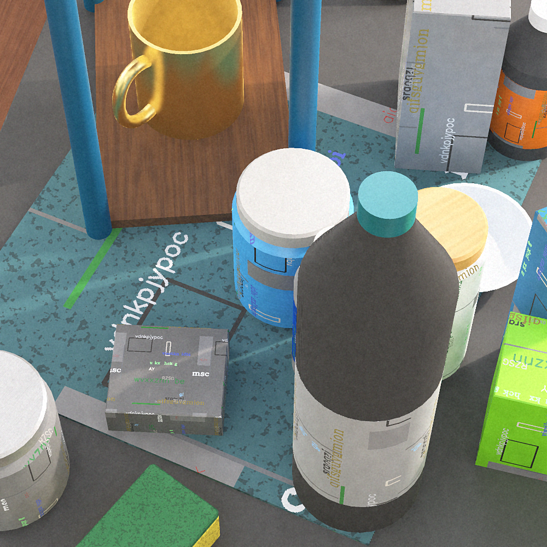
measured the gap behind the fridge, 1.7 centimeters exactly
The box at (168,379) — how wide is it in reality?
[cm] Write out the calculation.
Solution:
Distance from the camera ≈ 97.1 cm
Edge pixels: (109, 377), (226, 382)
Size in pixels = sqrt((226 - 109)^2 + (382 - 377)^2) = 117 px
Focal length ≈ 1410 px
Actual size = distance from the camera * size in pixels / focal length = 97.1 * 117 / 1410 = 8.1 cm
